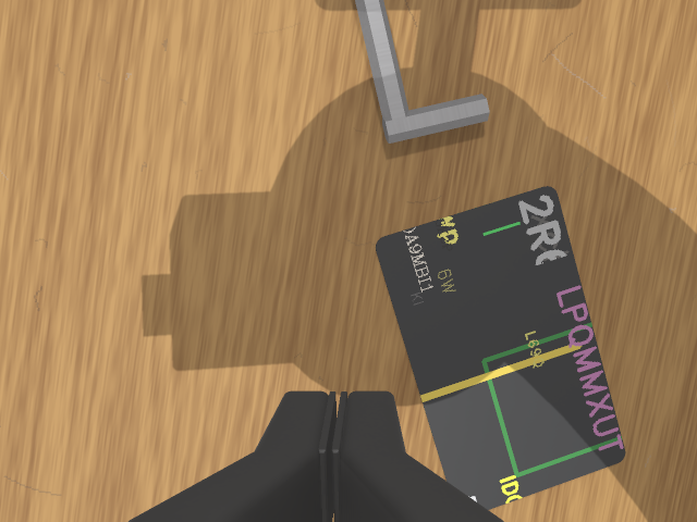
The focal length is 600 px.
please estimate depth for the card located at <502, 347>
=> 6.6in.
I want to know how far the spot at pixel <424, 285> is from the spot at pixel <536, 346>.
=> 1.5in.
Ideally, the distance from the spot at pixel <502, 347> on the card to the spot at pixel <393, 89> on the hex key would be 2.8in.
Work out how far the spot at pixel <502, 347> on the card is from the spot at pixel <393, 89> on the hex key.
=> 3.1in.
